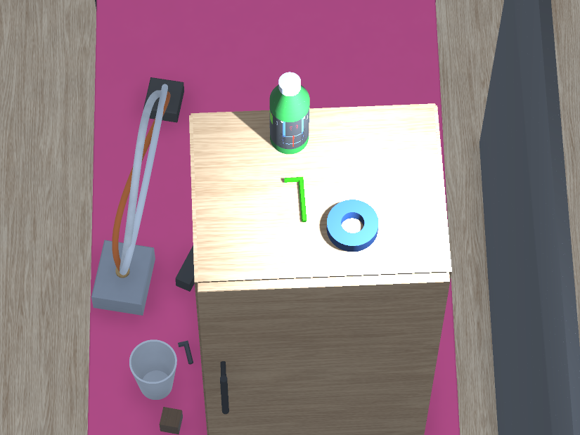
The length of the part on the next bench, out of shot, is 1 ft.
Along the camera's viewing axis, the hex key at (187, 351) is 12 ft out.
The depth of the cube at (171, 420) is 11 ft.
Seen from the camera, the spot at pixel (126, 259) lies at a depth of 12 ft.
